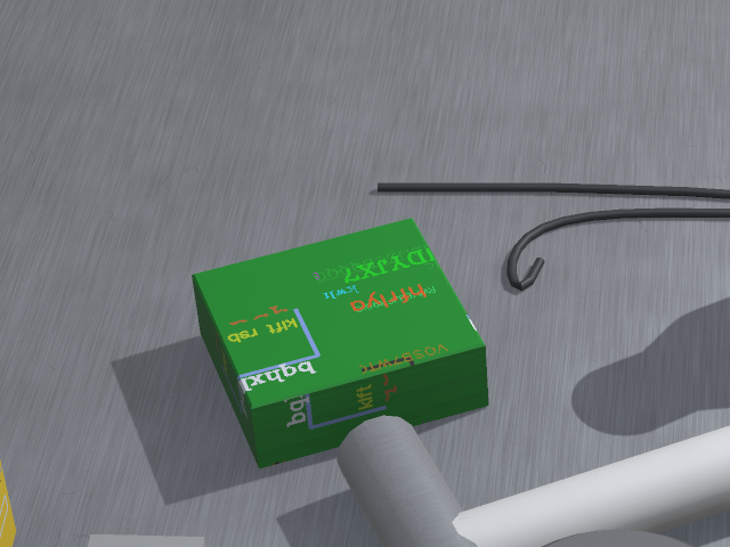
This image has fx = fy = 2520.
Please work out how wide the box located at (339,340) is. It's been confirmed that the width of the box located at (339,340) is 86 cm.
Roughly 86 mm. The 86 cm figure must have the wrong number or unit.
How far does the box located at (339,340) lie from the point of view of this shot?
821 mm.
